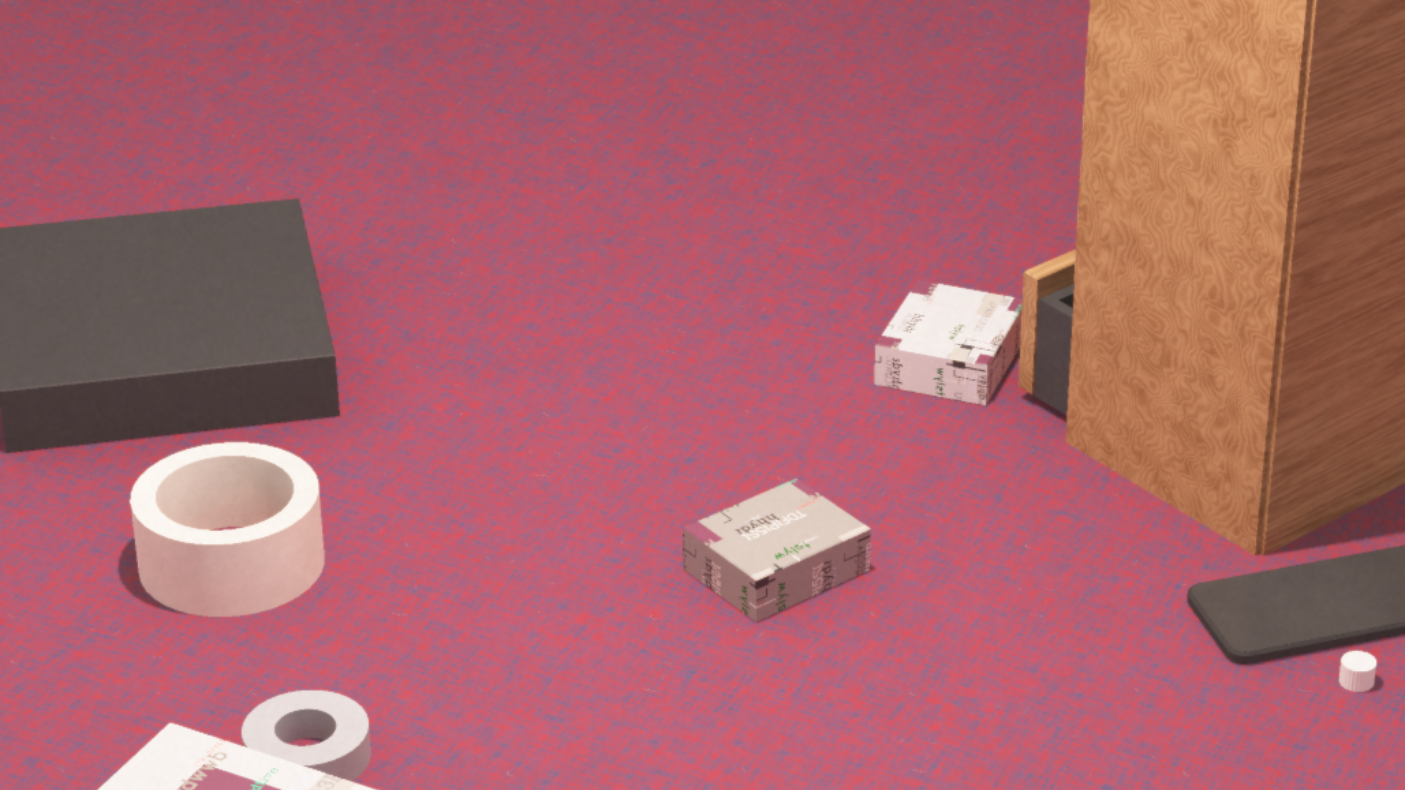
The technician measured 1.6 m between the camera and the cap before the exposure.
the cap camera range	1.6 m
